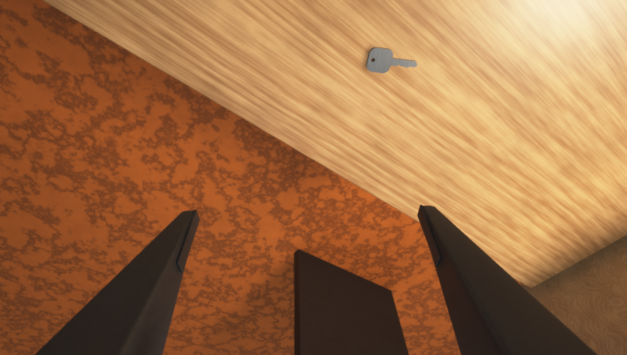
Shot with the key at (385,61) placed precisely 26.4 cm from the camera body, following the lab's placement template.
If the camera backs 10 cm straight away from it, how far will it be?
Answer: 36.4 cm
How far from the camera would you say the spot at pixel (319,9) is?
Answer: 24.2 cm
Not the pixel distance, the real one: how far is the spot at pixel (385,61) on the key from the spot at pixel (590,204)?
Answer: 30.9 cm
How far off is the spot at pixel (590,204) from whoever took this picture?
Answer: 37.8 cm
